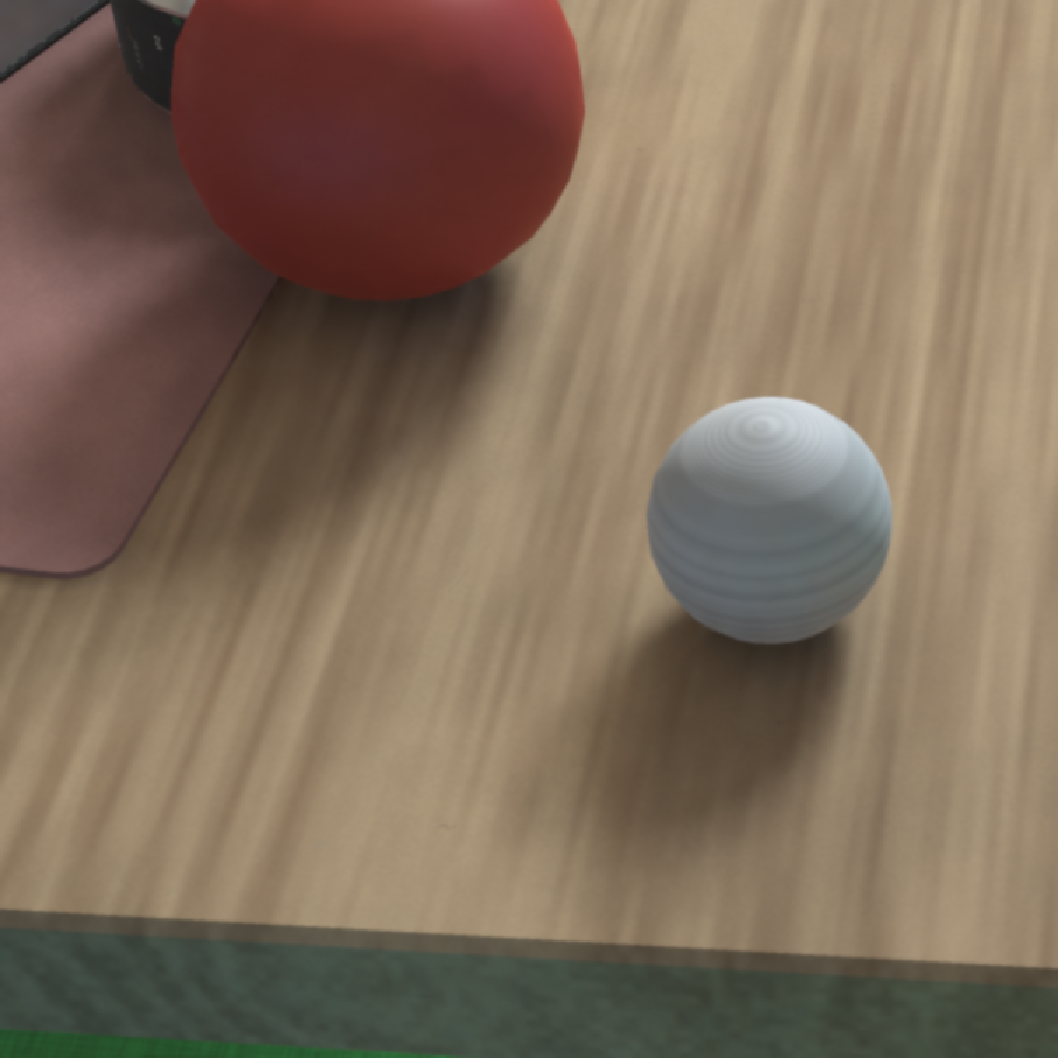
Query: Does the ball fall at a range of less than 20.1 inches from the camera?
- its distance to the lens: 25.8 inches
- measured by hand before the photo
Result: No
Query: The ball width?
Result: The ball measures 2.1 inches across.
